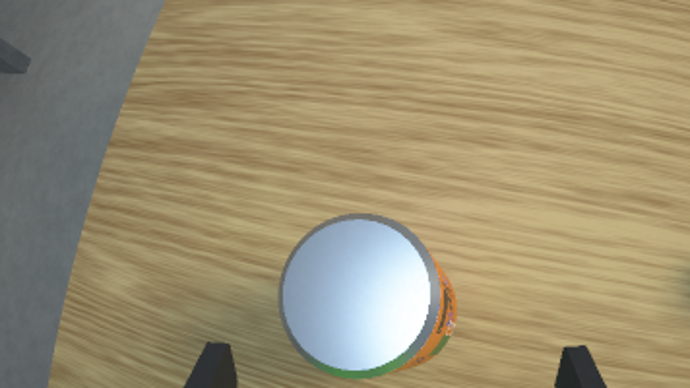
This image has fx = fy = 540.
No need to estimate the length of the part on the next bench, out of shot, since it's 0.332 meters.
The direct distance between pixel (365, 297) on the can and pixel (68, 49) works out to 2.002 meters.
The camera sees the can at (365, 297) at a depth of 0.226 meters.
